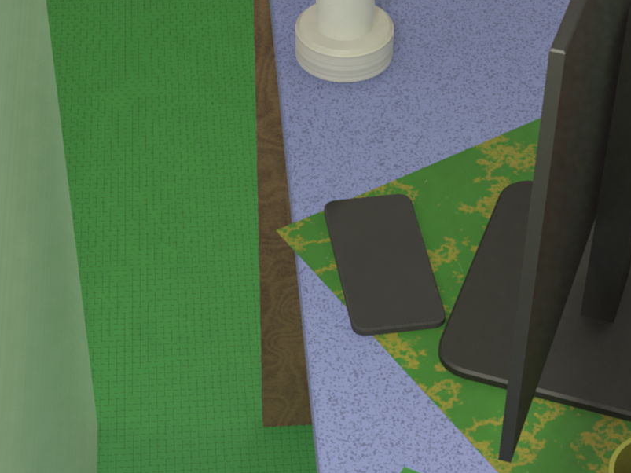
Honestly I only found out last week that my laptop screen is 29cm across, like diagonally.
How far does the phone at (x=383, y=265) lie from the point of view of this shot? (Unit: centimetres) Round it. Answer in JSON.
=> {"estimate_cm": 131}
